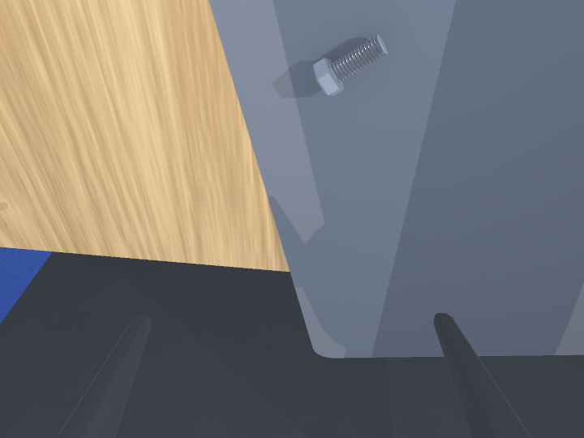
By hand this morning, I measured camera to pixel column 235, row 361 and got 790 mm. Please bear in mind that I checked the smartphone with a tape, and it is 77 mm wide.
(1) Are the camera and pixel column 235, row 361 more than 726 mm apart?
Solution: yep
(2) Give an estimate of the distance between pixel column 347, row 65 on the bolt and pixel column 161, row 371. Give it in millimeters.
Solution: 694 mm
